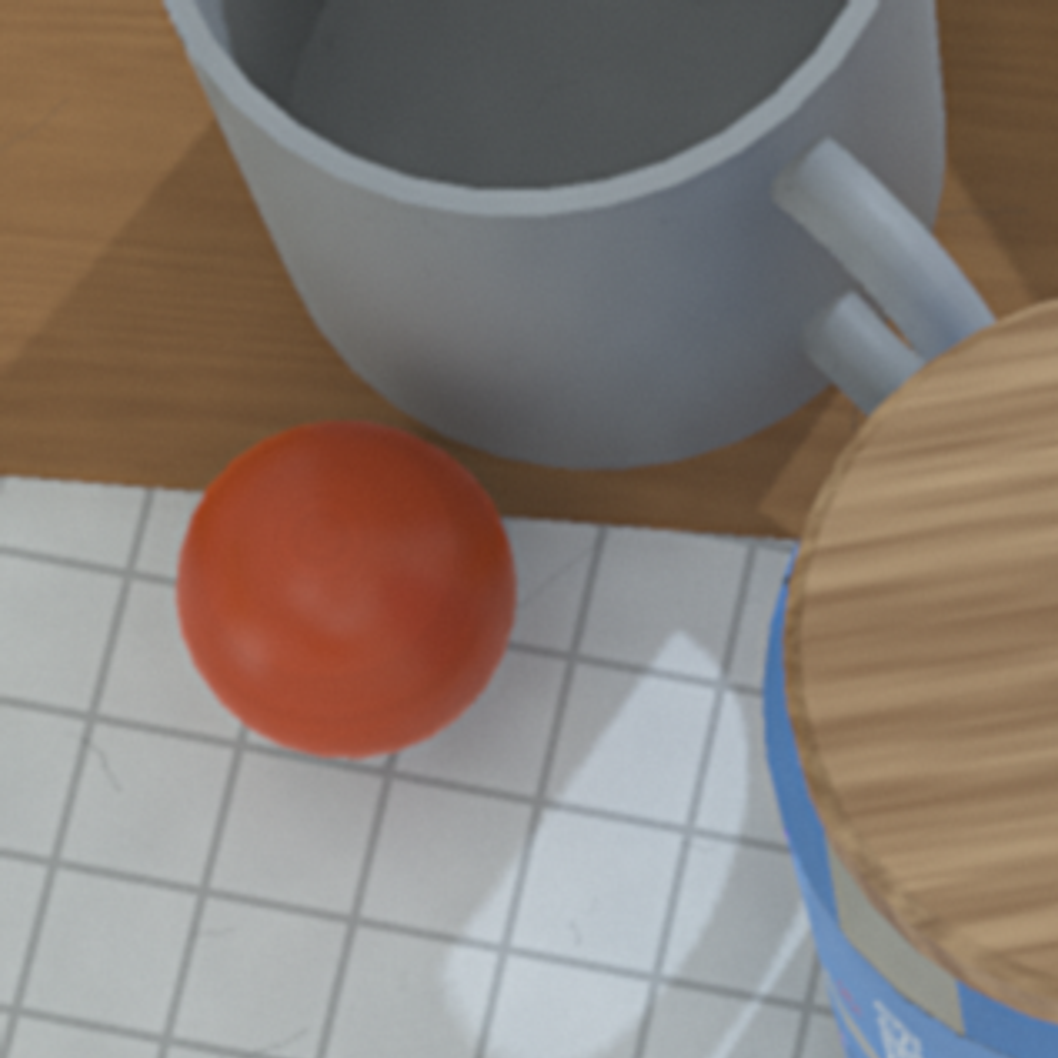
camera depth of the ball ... 58.5 cm
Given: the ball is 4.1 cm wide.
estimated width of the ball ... 4.1 cm
